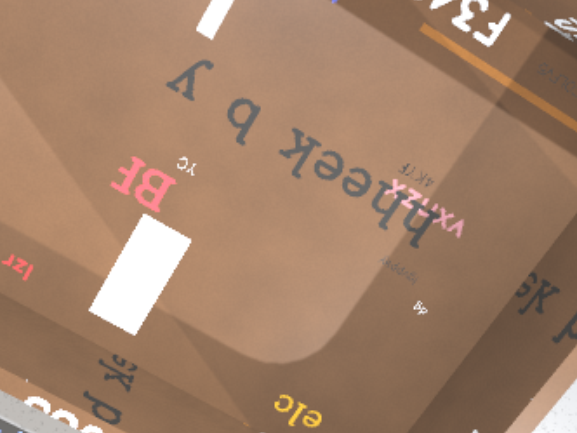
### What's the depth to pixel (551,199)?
~22 cm

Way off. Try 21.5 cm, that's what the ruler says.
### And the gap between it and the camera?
21.5 cm

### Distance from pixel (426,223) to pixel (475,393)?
~6 cm

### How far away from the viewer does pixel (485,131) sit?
~20.7 cm

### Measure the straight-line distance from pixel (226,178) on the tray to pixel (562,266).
~11.5 cm

